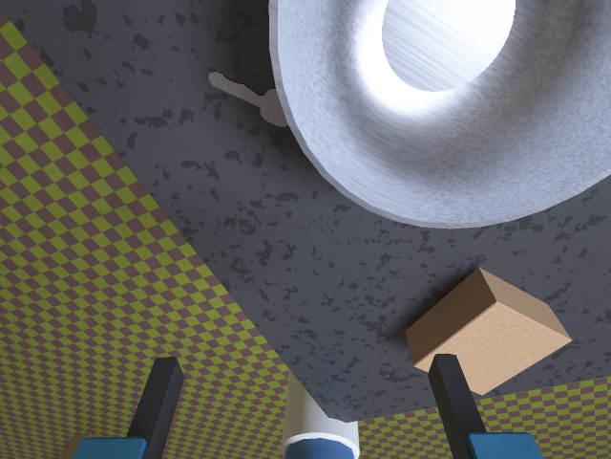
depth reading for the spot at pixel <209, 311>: 60.9 in
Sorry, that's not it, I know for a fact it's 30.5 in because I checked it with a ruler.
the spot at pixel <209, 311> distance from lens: 30.5 in
